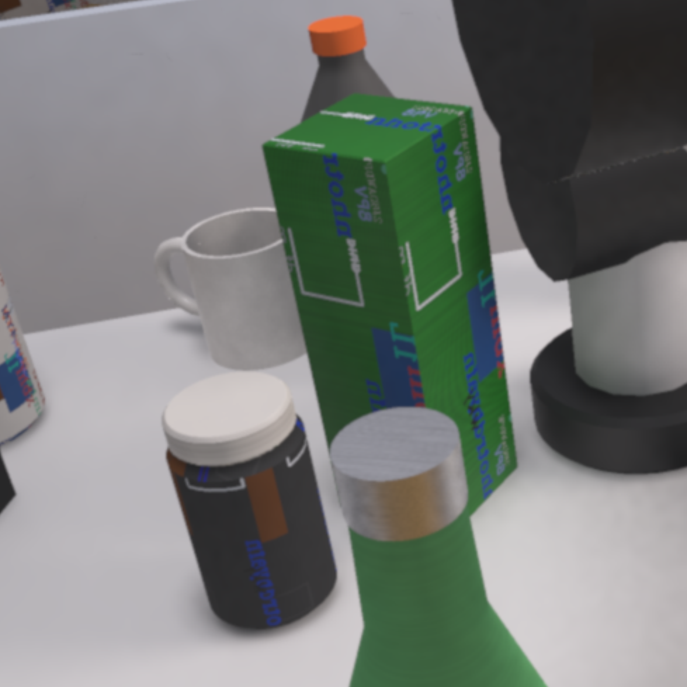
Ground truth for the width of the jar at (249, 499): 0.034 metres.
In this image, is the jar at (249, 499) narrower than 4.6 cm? Yes.
